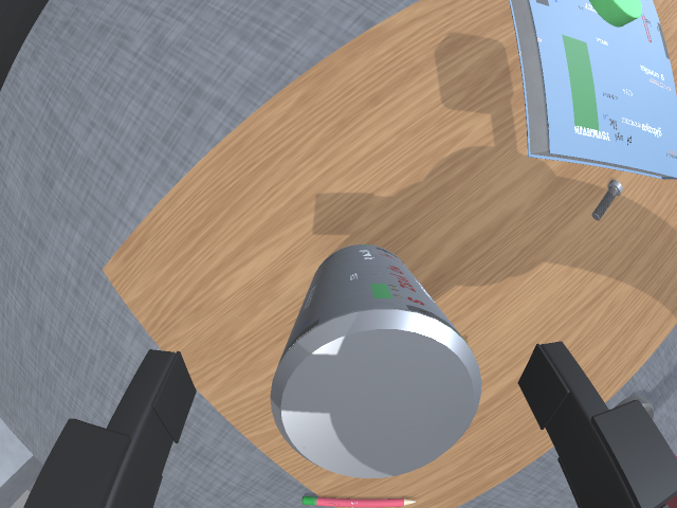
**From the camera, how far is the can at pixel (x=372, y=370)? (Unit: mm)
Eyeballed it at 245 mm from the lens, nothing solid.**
about 83 mm

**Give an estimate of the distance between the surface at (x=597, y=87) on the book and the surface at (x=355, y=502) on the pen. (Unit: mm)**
about 385 mm

